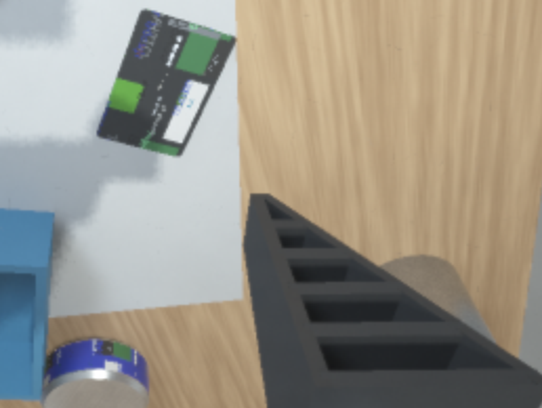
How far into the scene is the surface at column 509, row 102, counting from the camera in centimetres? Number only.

39.2

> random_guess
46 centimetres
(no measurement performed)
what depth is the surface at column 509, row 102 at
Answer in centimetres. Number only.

39.2

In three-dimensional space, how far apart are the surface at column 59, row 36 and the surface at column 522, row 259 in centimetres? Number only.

36.5

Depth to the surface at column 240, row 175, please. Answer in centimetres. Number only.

39.3

